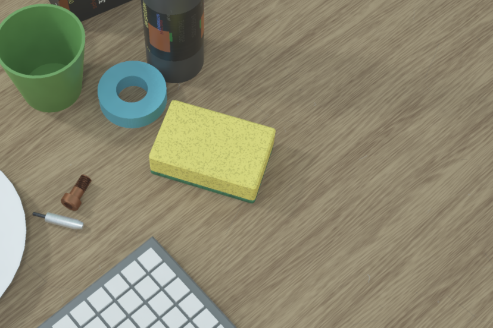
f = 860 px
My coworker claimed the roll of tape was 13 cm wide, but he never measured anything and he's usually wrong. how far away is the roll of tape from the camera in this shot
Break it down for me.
True size ≈ 6.8 cm
Edge pixels: (98, 97), (166, 91)
Size in pixels = √((166 − 98)² + (97 − 91)²) = 68 px
Depth = focal length × true size / size in pixels = 860 × 6.8 / 68 = 86.0 cm
